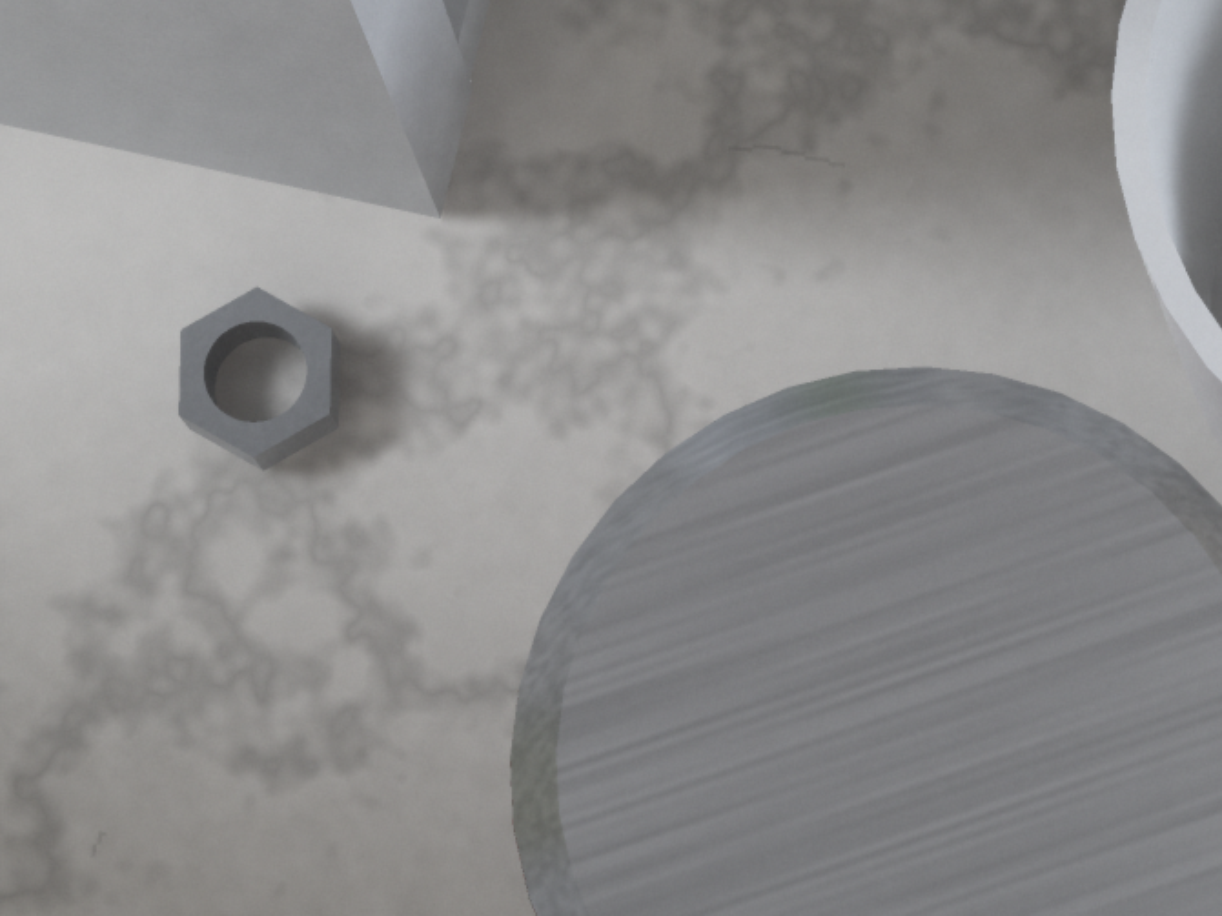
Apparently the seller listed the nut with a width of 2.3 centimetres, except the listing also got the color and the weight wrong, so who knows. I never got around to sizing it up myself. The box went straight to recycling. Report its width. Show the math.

Distance from the camera ≈ 50.3 cm
Opposite edges: (184, 421), (333, 337)
Span in the image = sqrt((333 - 184)^2 + (421 - 337)^2) = 171 px
Focal length ≈ 4740 px
Actual span = distance from the camera * span in the image / focal length = 50.3 * 171 / 4740 = 1.8 cm
